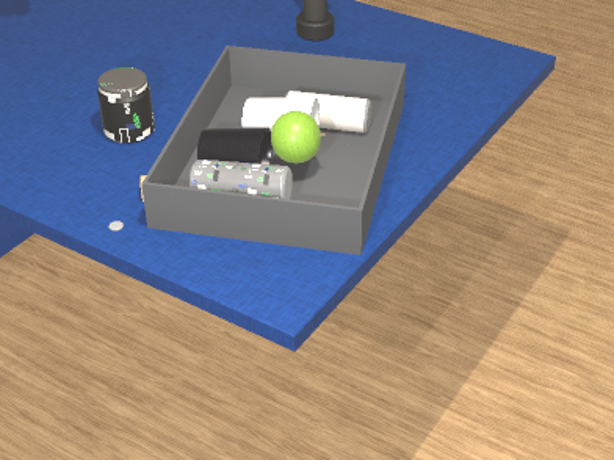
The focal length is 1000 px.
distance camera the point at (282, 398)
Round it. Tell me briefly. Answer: The camera sees the point at (282, 398) at a depth of 7 feet.
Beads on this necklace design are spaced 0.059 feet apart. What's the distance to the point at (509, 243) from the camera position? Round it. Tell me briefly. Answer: Relative to the camera, the point at (509, 243) sits at a depth of 8 feet.
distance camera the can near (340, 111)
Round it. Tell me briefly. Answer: The depth of the can near (340, 111) is 5 feet.
